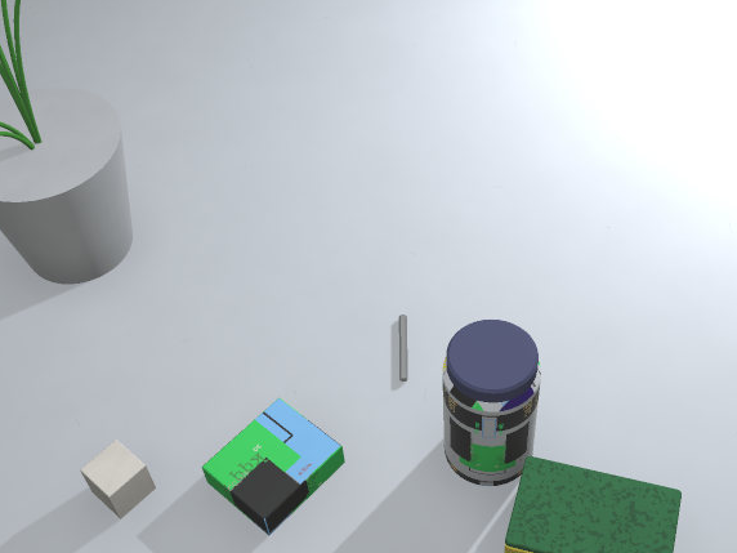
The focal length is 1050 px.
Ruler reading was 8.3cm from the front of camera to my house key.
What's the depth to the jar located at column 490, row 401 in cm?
70.7
